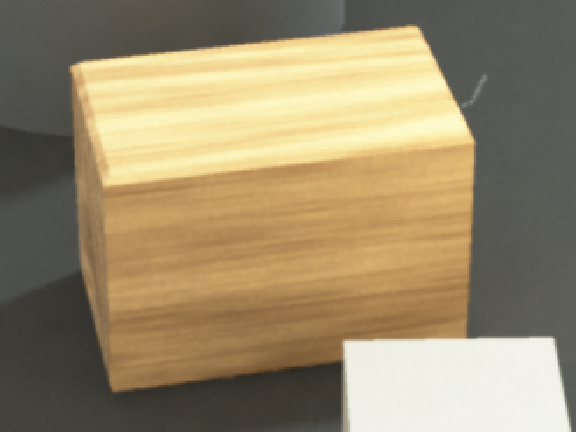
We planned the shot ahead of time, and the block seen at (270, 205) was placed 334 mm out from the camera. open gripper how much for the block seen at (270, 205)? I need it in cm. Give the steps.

Distance from the camera = 33.4 cm, as given
Edges: (79, 229), (472, 186)
Size in pixels = √((472 - 79)² + (229 - 186)²) = 395 px
Focal length ≈ 2690 px
Actual size = distance from the camera · size in pixels / focal length = 33.4 · 395 / 2690 = 4.9 cm
